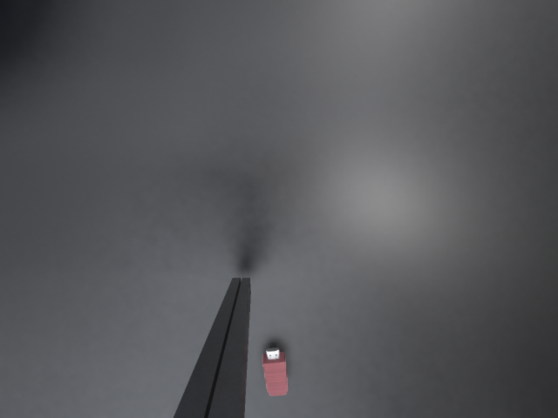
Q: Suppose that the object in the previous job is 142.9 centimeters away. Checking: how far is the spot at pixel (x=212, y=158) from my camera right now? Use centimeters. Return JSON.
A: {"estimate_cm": 9.6}
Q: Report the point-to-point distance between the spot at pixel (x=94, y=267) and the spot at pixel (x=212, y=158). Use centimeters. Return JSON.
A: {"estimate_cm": 9}
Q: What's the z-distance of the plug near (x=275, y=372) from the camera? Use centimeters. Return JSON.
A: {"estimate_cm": 13.2}
